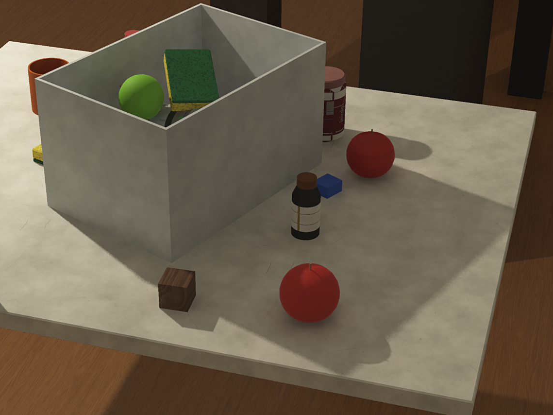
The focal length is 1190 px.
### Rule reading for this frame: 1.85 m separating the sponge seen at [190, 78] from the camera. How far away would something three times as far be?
5.55 m.

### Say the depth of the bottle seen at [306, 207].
1.77 m.

